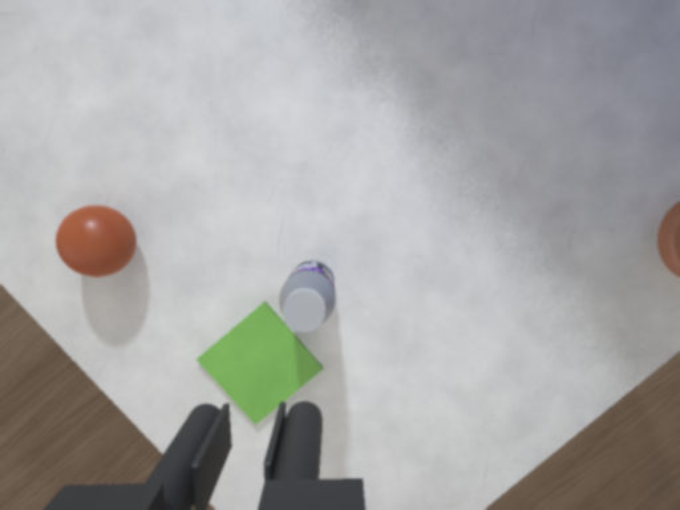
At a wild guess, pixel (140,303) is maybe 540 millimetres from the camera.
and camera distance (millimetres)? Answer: 471 millimetres
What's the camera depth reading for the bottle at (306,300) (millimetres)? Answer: 332 millimetres
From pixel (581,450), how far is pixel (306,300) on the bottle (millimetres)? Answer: 1311 millimetres
